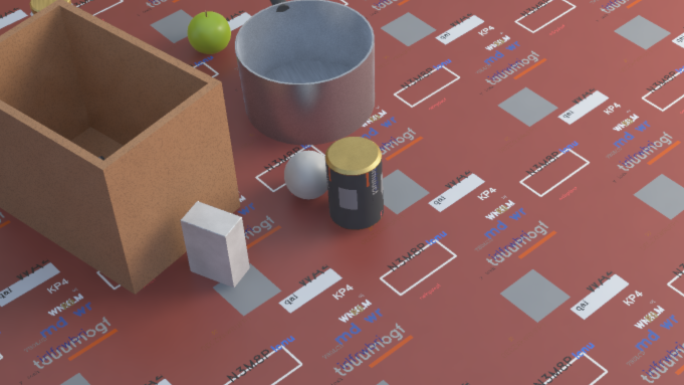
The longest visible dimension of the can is 0.12 meters.
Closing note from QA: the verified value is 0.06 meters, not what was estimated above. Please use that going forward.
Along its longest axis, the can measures 0.06 meters.
